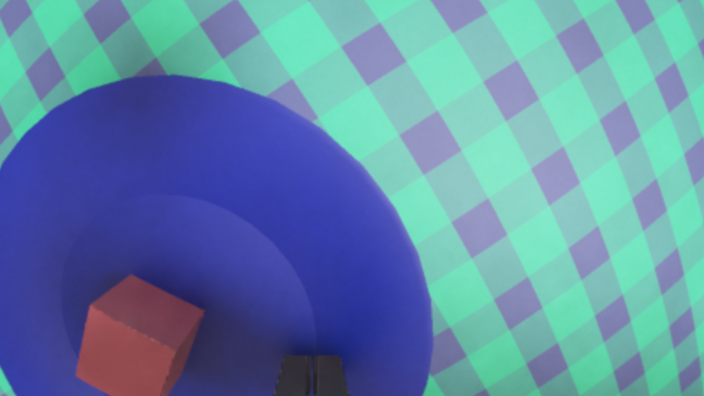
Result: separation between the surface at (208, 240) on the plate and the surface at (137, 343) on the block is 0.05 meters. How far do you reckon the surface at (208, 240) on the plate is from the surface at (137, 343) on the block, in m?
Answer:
0.05
